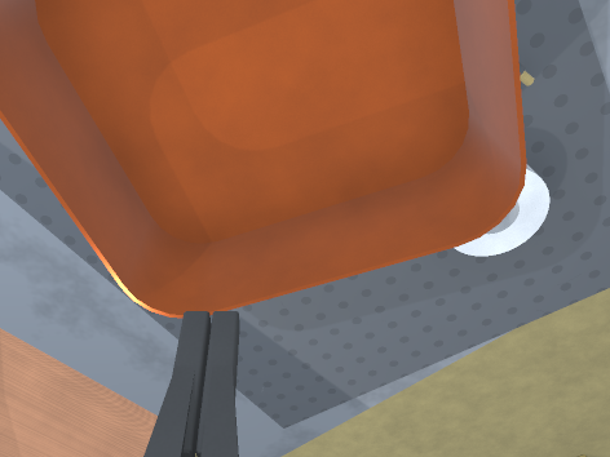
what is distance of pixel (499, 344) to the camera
132.5 centimeters.
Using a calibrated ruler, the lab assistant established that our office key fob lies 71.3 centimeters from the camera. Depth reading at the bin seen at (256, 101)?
30.1 centimeters.
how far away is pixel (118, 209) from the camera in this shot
29.7 centimeters.
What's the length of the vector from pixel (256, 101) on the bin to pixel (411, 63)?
9.4 centimeters.
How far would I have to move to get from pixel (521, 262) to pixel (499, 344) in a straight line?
104.1 centimeters.
